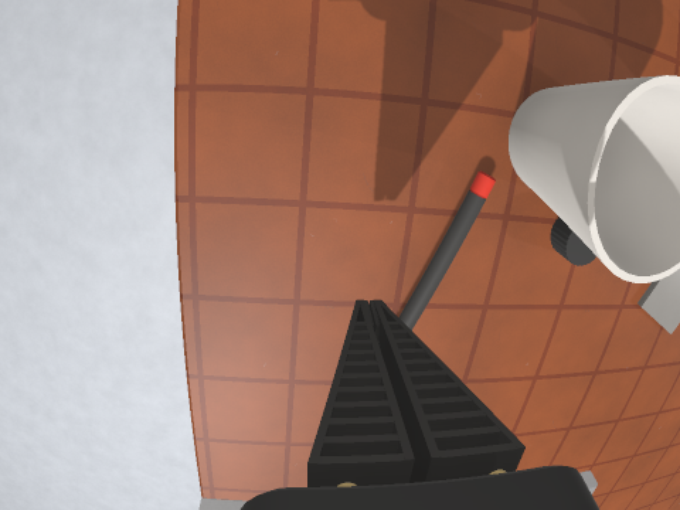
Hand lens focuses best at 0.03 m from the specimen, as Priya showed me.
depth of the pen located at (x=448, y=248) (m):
0.22
